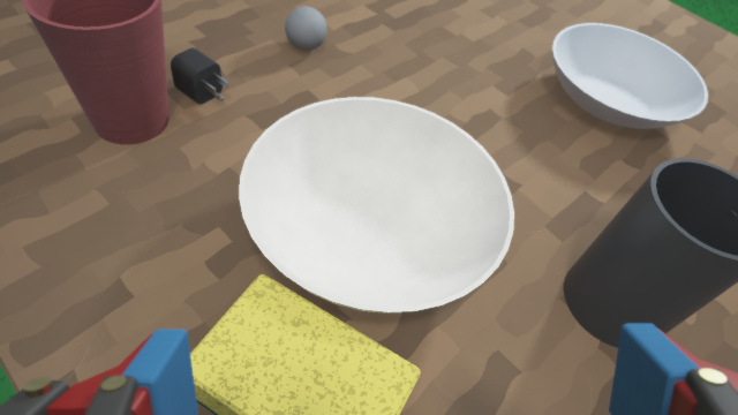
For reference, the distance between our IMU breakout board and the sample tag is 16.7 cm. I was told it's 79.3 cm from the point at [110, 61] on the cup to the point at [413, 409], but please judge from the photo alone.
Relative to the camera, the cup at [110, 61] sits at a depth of 32 cm.
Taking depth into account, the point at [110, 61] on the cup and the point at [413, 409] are 28.4 cm apart.
